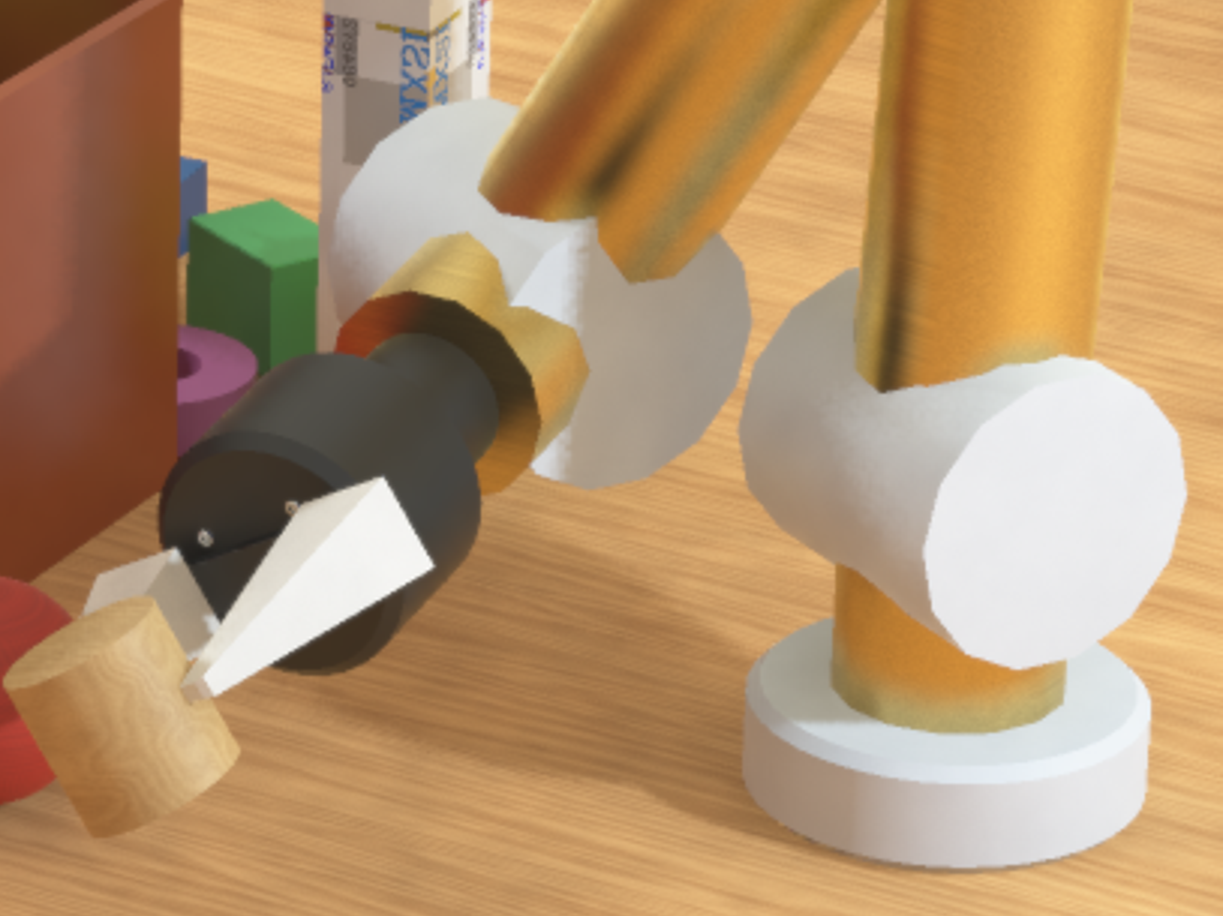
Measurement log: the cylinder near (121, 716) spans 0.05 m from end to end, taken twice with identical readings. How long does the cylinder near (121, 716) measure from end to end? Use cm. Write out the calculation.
Real span = 5.0 cm (as stated)
No estimate is needed, so the answer is 5.0 cm.
